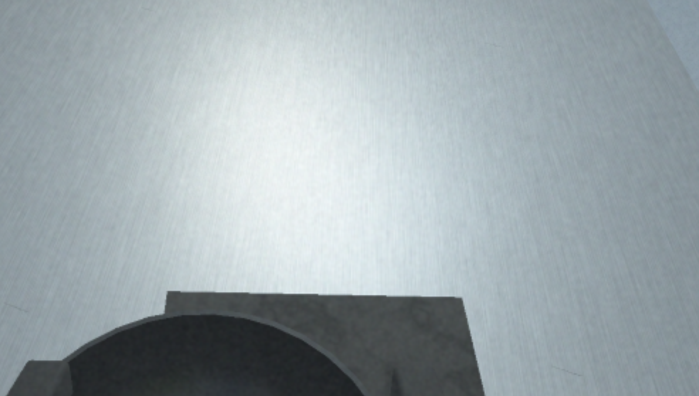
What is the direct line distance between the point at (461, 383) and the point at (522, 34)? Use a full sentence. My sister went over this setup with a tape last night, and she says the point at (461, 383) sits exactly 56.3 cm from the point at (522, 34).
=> A straight line from the point at (461, 383) to the point at (522, 34) would be 56.3 cm long.
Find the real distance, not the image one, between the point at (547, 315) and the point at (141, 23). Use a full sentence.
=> The point at (547, 315) and the point at (141, 23) are 62.9 cm apart.
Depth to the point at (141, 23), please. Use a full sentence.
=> The depth at the point at (141, 23) is 79.4 cm.
